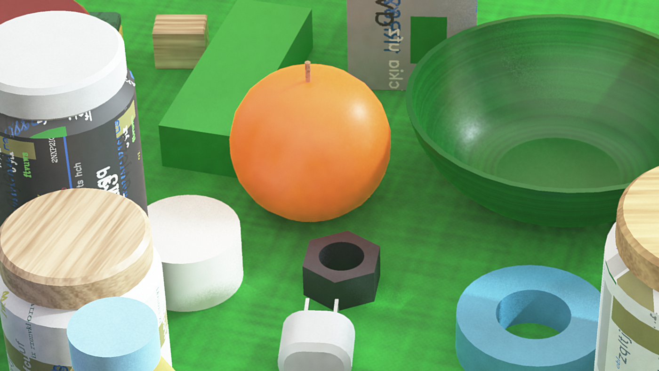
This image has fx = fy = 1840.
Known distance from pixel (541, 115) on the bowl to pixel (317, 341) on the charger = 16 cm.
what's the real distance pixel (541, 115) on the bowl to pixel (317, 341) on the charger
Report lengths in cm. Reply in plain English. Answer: Measured point to point, pixel (541, 115) on the bowl and pixel (317, 341) on the charger are 16 cm apart.
